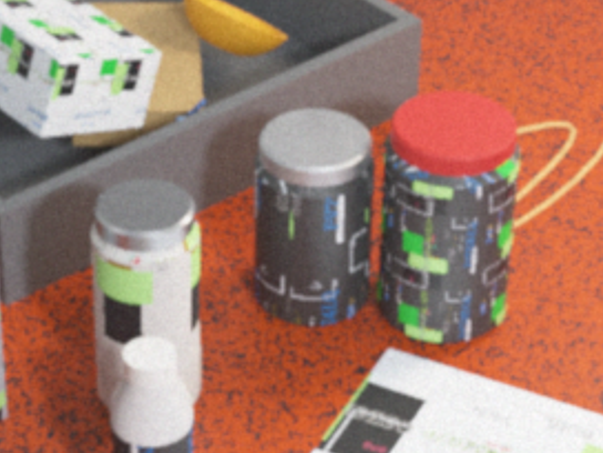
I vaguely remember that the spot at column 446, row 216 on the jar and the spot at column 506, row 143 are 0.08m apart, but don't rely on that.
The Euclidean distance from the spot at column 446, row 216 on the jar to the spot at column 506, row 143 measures 0.06m.
